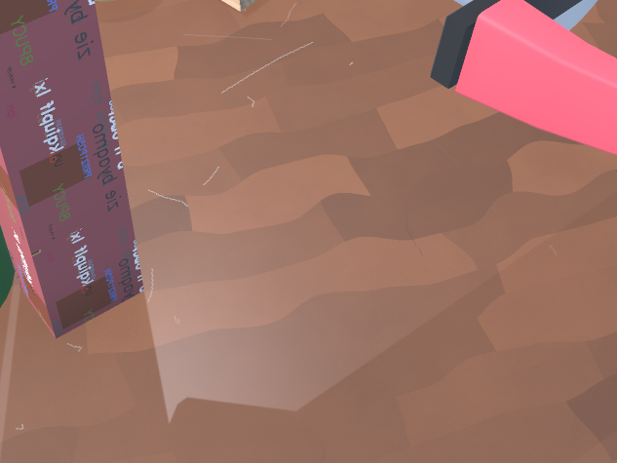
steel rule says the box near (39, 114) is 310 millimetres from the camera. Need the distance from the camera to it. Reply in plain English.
The depth of the box near (39, 114) is 310 millimetres.

